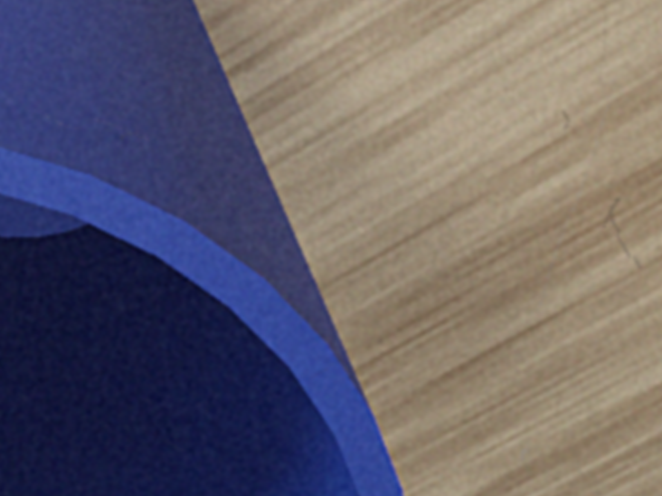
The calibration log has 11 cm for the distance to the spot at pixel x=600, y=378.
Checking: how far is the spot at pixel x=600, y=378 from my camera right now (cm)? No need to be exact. 11
